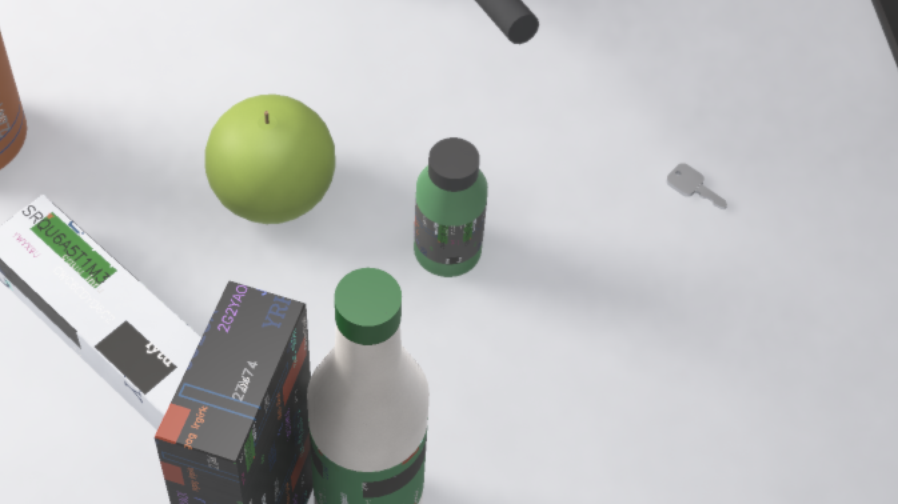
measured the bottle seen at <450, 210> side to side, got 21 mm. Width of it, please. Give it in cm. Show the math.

Real size = 2.1 cm (as stated)
Answer: 2.1 cm
